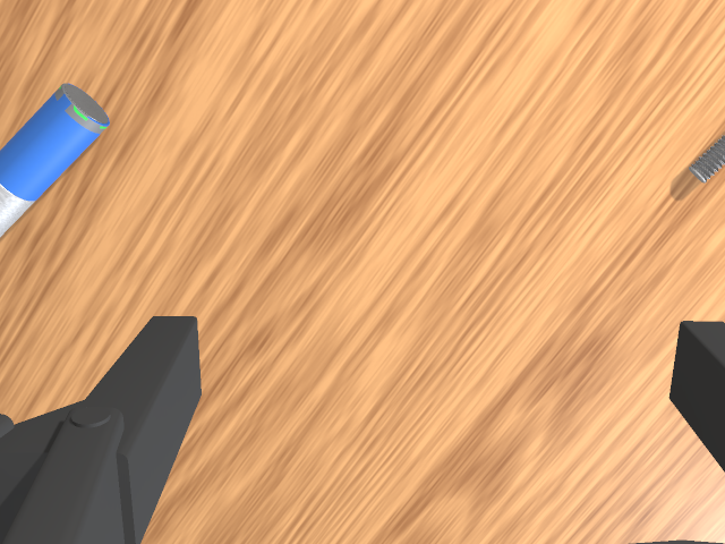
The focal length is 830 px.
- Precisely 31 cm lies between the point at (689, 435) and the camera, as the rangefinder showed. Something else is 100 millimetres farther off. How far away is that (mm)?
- It works out to 410 millimetres.
